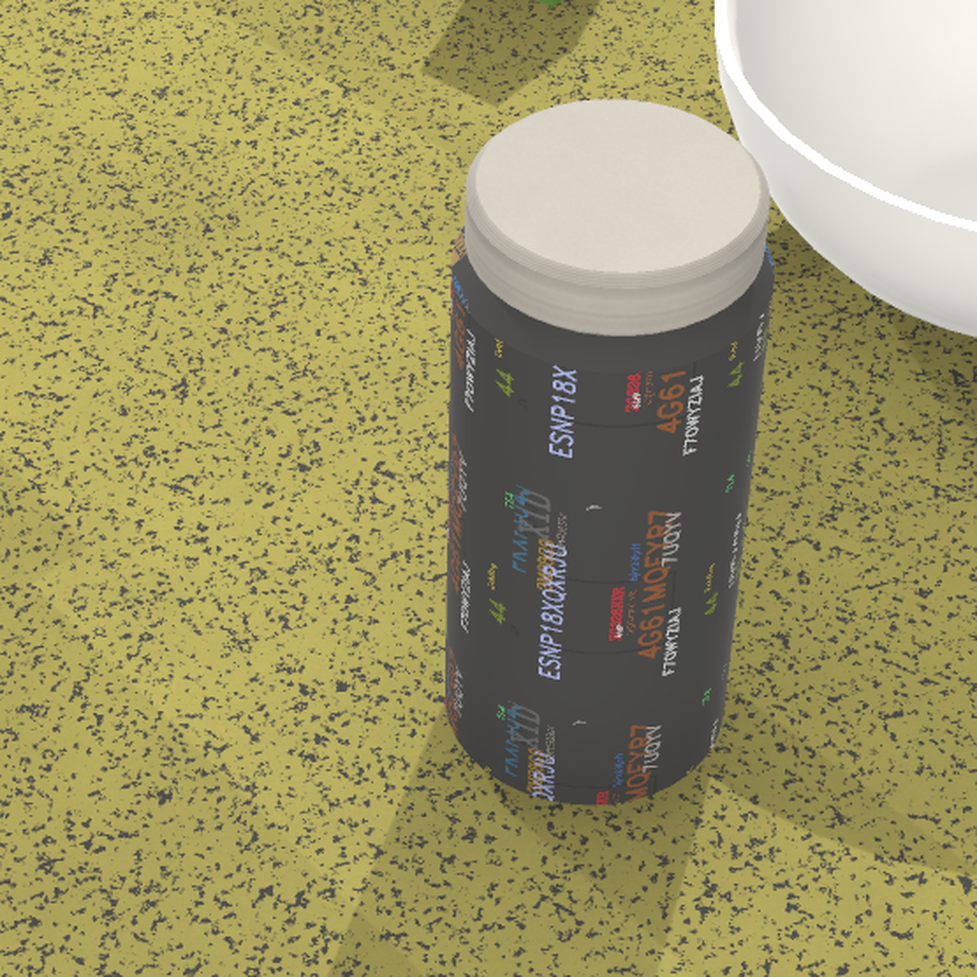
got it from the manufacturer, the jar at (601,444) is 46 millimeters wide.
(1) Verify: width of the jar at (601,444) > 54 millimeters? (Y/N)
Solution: N
